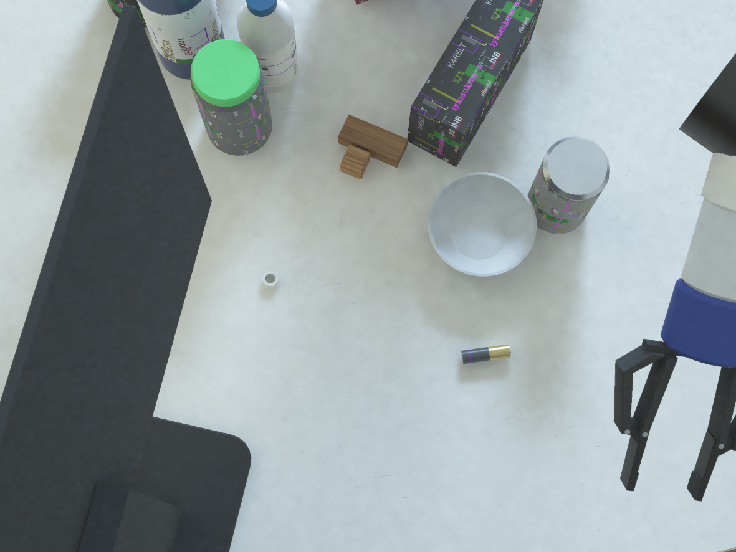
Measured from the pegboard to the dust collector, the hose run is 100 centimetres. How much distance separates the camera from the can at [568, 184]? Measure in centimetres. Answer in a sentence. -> The camera is 110.2 cm from the can at [568, 184].
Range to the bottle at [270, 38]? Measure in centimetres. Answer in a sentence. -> The camera is 113.9 cm from the bottle at [270, 38].
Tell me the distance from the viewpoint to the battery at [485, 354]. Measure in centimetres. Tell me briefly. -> 116.8 cm or so.
